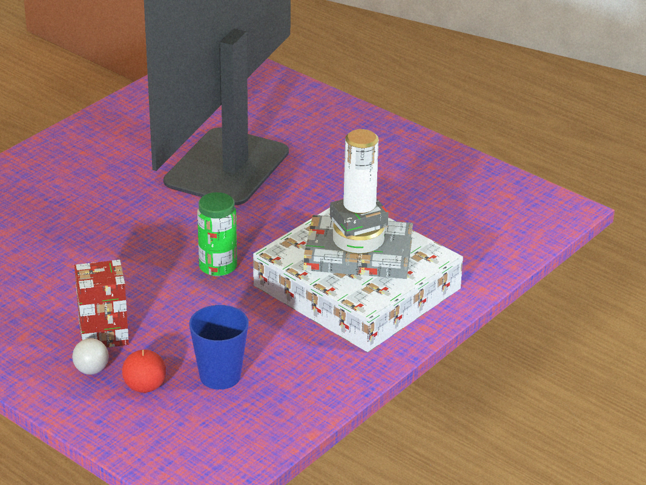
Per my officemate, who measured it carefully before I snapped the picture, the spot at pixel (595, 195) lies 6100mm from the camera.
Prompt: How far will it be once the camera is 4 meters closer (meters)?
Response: 2.1

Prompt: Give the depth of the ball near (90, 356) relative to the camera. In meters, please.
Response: 3.62

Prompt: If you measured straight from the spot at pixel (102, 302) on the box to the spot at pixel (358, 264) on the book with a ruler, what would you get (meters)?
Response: 0.57

